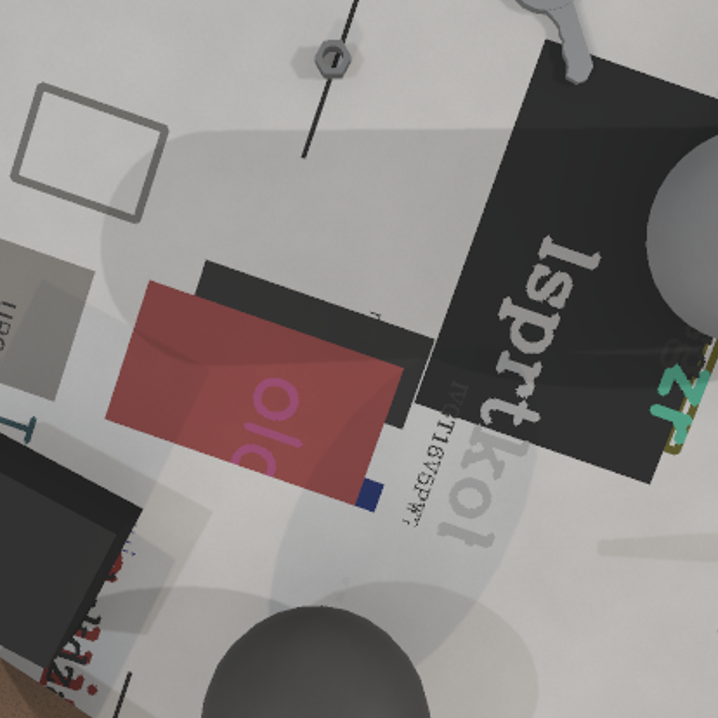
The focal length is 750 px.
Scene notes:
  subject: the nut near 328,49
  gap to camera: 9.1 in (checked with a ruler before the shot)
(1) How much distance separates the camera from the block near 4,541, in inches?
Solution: 8.1 in from the camera.
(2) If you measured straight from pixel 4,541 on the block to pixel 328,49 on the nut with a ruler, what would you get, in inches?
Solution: I get 6.8 in.
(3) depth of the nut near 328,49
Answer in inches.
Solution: It's 9.1 in, as stated.
